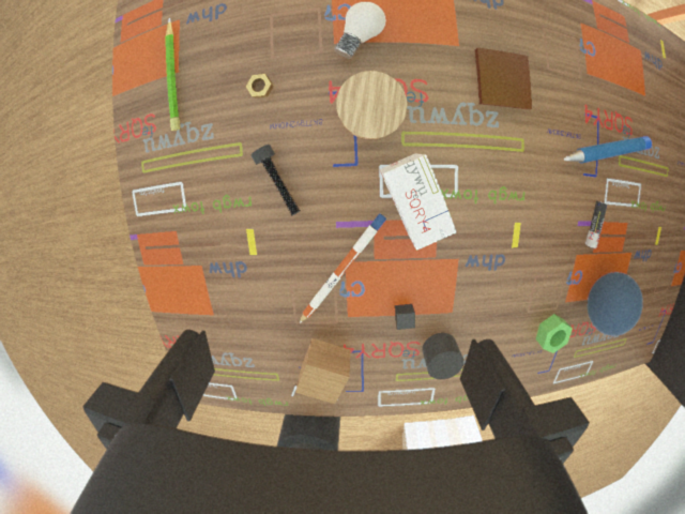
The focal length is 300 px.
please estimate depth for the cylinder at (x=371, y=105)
~19.9cm.
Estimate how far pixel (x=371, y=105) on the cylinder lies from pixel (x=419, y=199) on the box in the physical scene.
~7.8cm.
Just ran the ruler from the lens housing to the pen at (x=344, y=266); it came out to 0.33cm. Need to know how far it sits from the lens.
It looks closer to 27.3cm, so I'd double-check that 0.33cm.
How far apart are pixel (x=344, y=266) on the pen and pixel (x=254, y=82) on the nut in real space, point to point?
~18.3cm.
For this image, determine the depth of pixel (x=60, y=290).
~147.9cm.
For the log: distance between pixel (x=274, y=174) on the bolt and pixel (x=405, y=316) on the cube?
~17.5cm.
